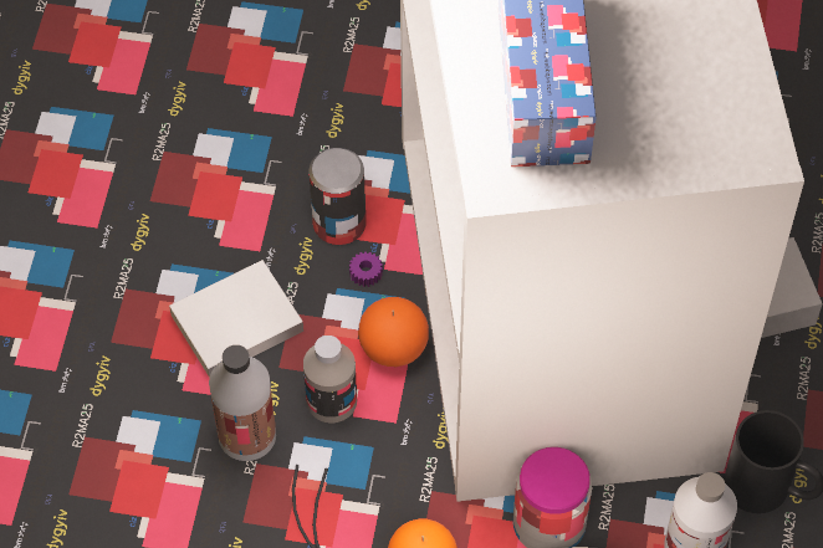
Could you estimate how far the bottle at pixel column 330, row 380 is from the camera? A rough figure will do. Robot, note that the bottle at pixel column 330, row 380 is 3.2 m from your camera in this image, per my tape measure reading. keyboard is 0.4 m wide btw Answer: 3.2 m
